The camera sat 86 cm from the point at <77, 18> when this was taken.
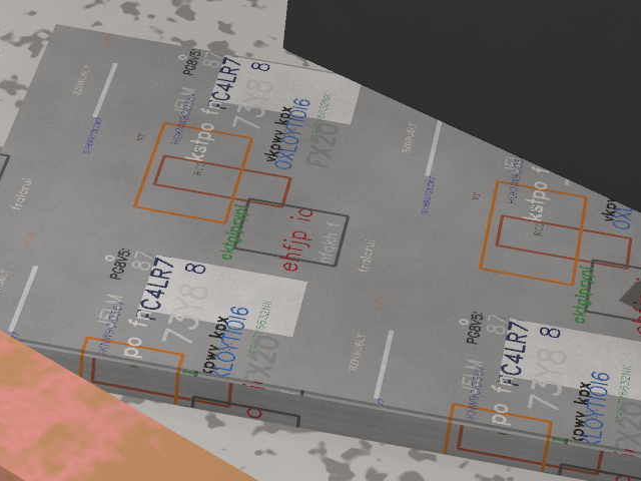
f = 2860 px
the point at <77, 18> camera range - 86 cm
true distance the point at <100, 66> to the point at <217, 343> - 12.2 cm
